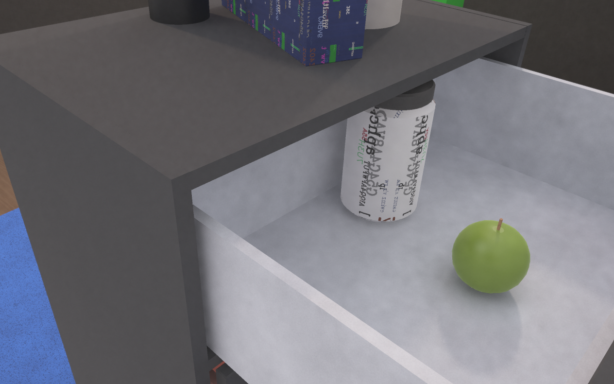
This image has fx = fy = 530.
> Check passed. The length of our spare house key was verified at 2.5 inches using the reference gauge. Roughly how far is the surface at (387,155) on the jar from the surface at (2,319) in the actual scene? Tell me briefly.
roughly 36 inches
